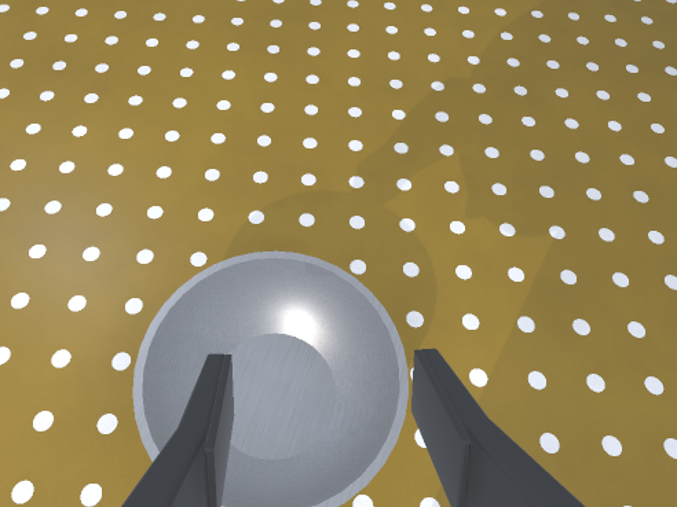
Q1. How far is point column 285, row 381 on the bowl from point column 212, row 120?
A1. Straight line: 14.4cm.

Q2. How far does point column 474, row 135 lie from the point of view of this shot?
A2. Maybe 28.1cm.

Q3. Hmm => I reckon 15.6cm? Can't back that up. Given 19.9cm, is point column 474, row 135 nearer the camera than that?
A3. no

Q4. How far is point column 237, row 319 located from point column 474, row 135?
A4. 16.1cm or so.

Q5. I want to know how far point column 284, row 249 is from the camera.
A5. 23.7cm.

